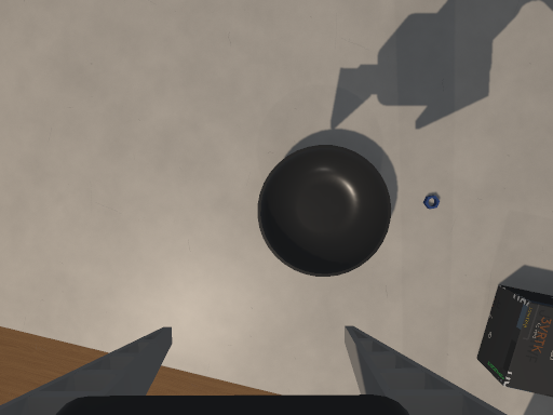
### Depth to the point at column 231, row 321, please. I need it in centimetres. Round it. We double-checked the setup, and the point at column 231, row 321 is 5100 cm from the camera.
5100 cm can't be right. It looks like about 38 cm.

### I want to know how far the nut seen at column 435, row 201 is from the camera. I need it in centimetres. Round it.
Roughly 35 cm

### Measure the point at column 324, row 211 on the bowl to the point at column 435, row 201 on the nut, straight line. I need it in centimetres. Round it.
Roughly 11 cm

